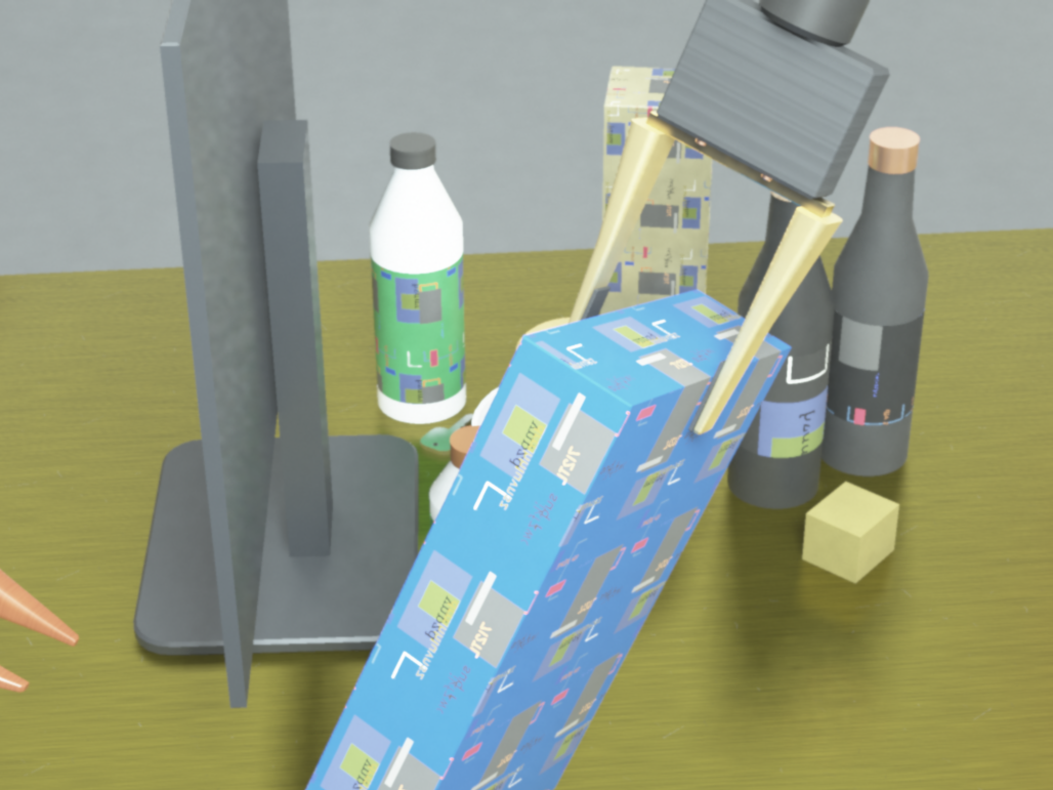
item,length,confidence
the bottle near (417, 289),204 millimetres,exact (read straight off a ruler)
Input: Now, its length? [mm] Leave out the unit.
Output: 204
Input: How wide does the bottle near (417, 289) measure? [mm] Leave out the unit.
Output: 60
